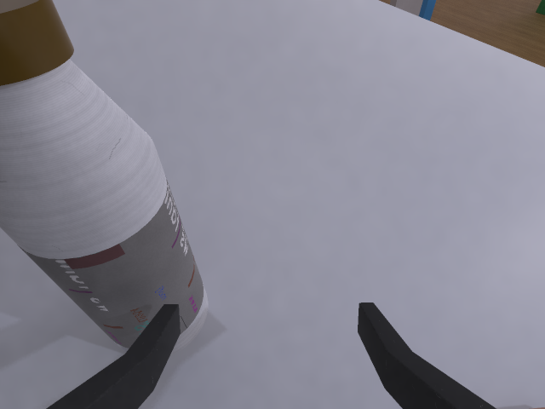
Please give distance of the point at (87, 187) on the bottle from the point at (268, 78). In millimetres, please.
330
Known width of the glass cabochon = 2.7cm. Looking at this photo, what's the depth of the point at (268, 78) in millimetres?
380
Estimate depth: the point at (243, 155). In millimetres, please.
280
